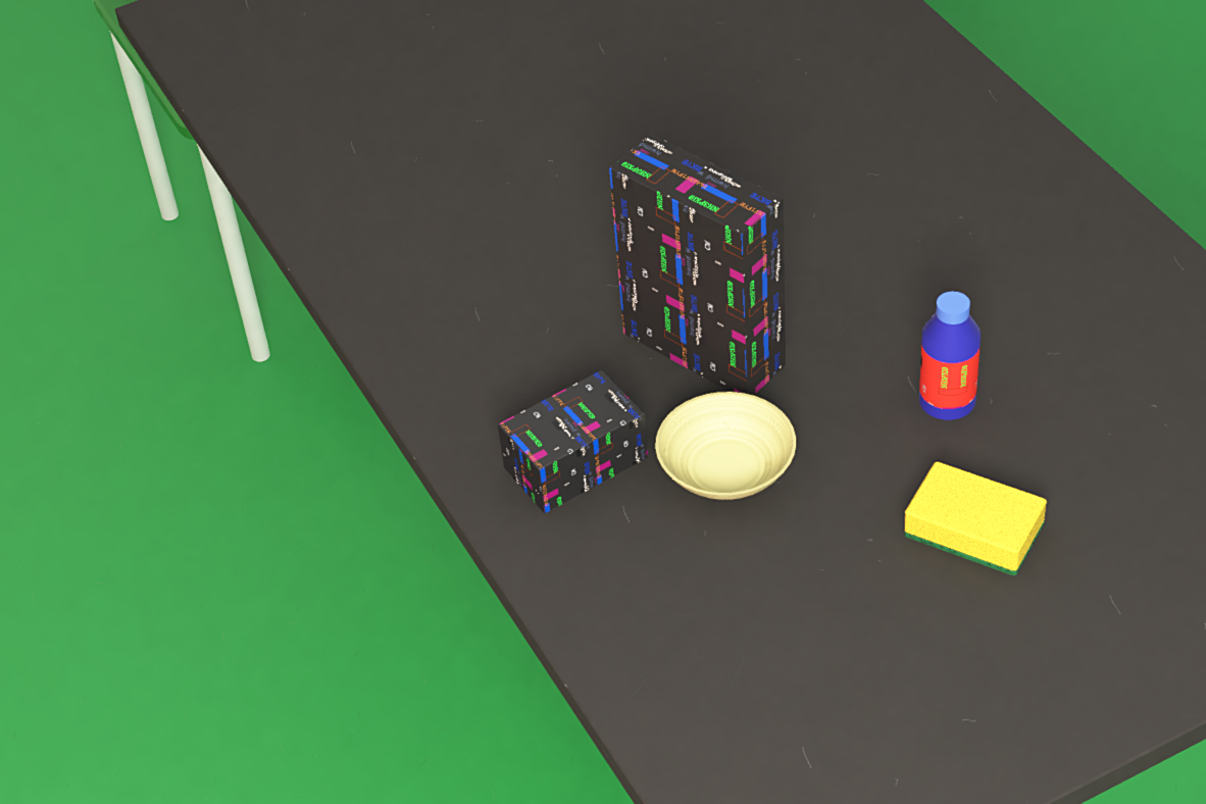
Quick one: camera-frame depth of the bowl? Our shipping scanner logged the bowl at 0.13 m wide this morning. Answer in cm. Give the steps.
Physical size = 13.0 cm (as stated)
Opposite edges: (656, 445), (795, 445)
Apparent size = 795 - 656 = 139 px
Focal length ≈ 2260 px
Depth = focal length · physical size / apparent size = 2260 · 13.0 / 139 = 211.4 cm
